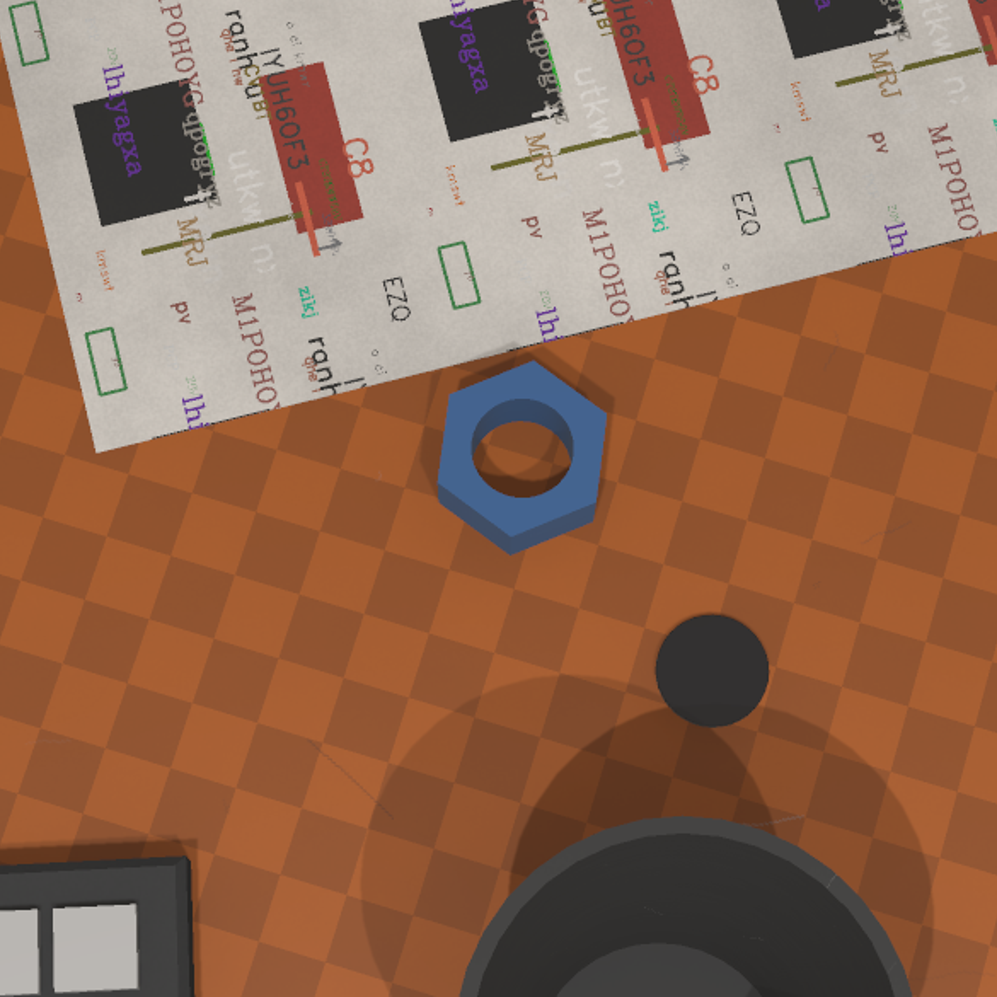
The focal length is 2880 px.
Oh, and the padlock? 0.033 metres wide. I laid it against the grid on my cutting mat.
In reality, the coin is 0.022 metres wide.
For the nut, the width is 0.032 metres.
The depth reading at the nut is 0.584 metres.
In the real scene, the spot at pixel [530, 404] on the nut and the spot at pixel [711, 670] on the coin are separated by 0.065 metres, point to point.
